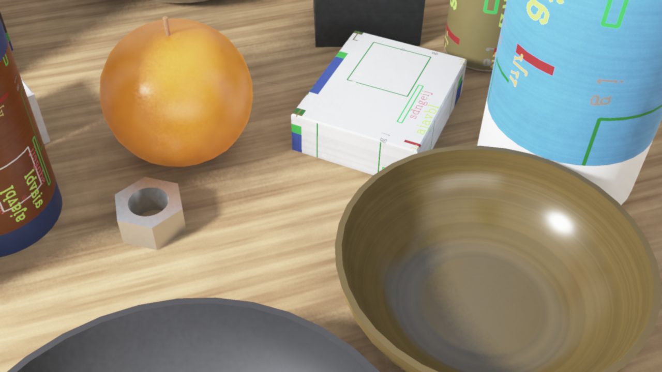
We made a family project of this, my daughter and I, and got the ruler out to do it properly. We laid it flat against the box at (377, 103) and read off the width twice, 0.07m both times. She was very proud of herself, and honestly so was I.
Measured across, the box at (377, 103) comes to 0.07m.
